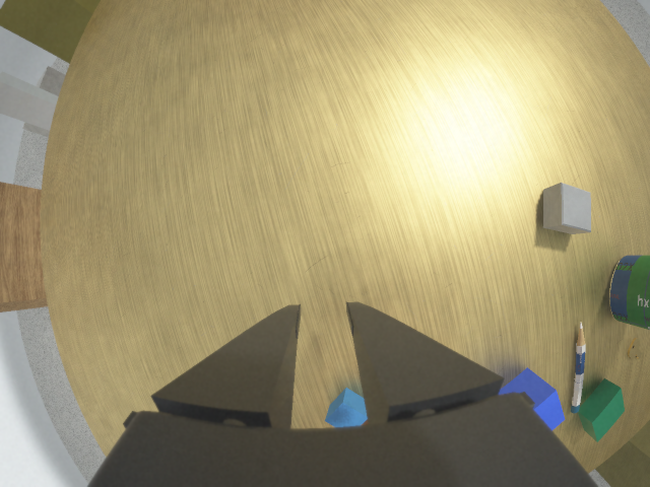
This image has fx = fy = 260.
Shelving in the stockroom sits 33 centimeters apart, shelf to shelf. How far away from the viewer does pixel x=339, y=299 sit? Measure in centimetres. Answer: 18.2
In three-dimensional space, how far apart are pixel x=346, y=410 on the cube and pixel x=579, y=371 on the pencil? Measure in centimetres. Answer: 21.7
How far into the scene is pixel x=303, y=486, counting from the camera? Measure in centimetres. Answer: 2.2
